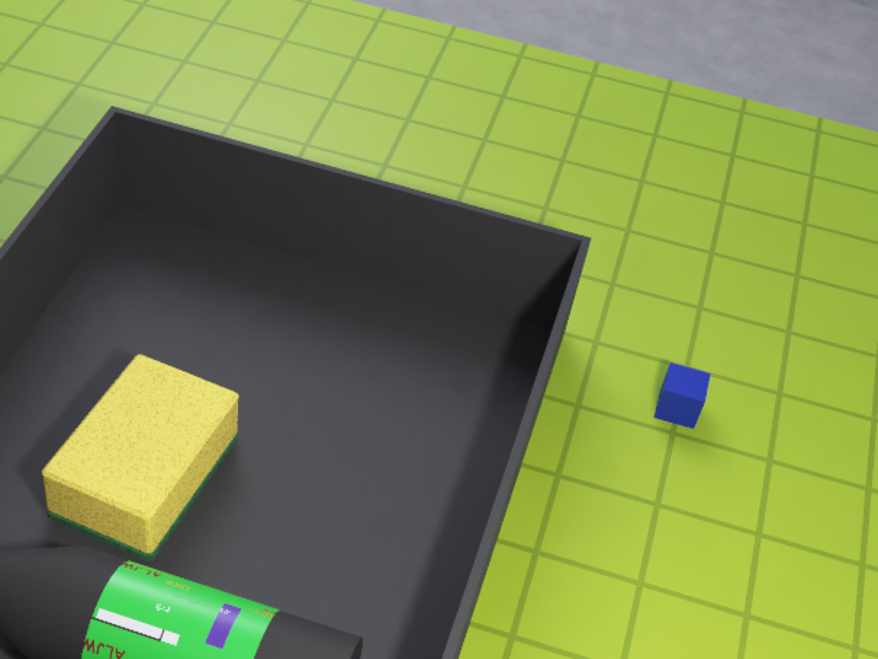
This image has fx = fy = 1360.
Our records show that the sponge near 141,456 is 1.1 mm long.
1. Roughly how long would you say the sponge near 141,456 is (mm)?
1.1 mm can't be right. It looks like about 102 mm.
